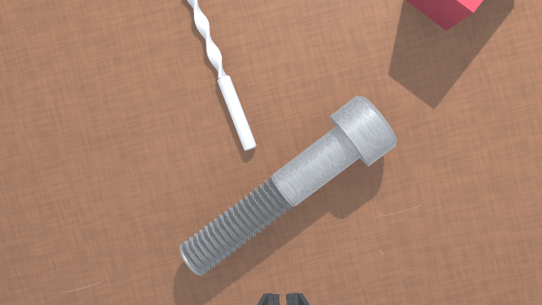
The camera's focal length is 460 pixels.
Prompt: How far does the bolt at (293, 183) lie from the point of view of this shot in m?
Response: ~0.219 metres.

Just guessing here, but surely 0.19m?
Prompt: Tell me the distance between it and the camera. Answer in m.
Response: ~0.219 metres.

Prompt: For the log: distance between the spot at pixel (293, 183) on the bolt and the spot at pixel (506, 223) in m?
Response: ~0.115 metres.

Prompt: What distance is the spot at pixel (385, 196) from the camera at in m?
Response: ~0.242 metres.

